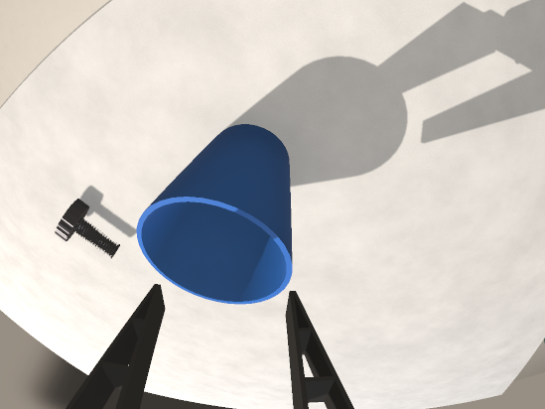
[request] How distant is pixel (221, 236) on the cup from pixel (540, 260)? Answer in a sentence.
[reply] The vector from pixel (221, 236) on the cup to pixel (540, 260) has a length of 337 mm.
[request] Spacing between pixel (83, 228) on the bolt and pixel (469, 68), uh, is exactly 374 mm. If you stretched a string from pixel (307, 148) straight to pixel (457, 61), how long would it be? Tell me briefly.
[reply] Between pixel (307, 148) and pixel (457, 61), the distance is 123 mm.
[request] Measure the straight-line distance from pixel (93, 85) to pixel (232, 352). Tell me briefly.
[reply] Straight-line distance, pixel (93, 85) to pixel (232, 352): 466 mm.
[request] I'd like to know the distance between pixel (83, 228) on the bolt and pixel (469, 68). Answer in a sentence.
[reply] The Euclidean distance from pixel (83, 228) on the bolt to pixel (469, 68) measures 374 mm.
